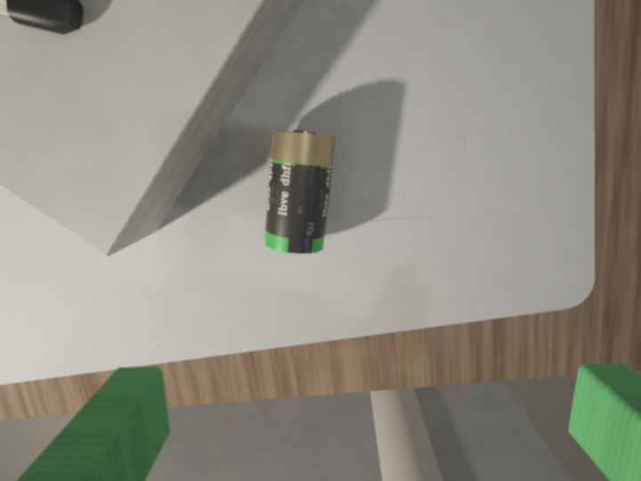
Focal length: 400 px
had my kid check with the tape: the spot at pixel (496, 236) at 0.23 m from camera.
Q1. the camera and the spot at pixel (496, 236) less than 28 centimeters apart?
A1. Yes.

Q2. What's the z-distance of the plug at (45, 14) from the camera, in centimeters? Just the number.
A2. 15

